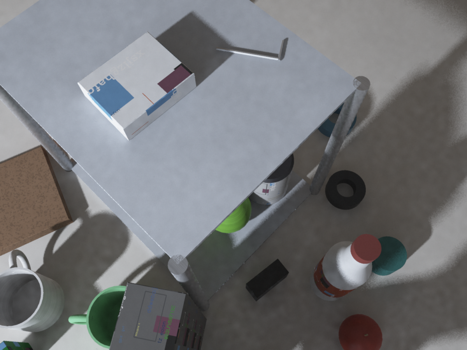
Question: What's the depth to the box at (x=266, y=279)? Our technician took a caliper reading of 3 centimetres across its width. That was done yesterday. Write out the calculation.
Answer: True size: about 3.0 cm (from the question)
Opposite edges: (260, 272), (273, 287)
Size in pixels = sqrt((273 - 260)^2 + (287 - 272)^2) = 20 px
Focal length: about 460 px
Distance from the camera = focal length * true size / size in pixels = 460 * 3.0 / 20 = 69.0 cm
